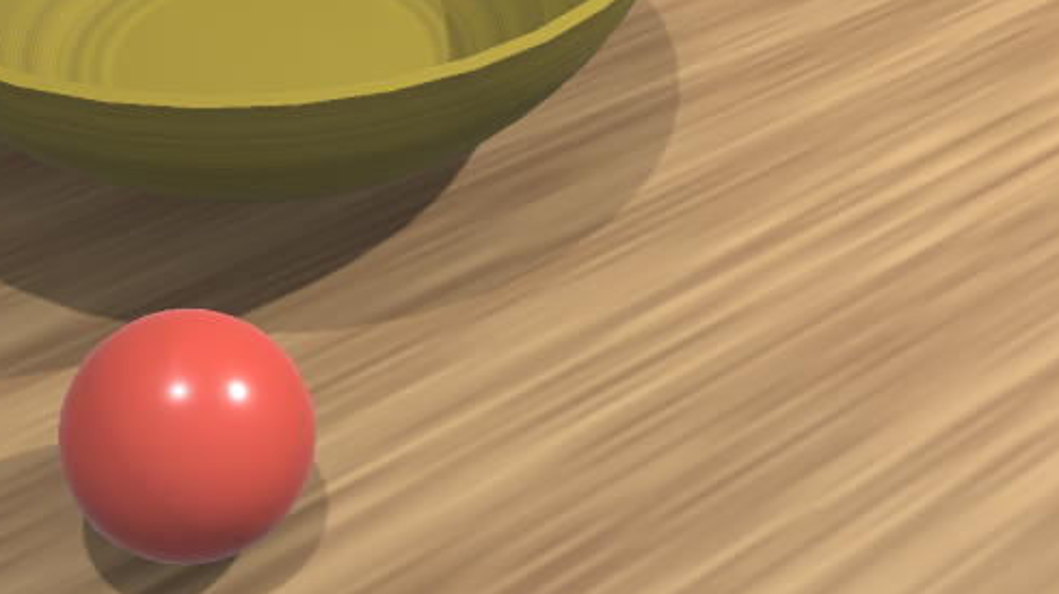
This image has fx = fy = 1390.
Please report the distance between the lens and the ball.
17.1cm.

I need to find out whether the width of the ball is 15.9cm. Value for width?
3.2cm.

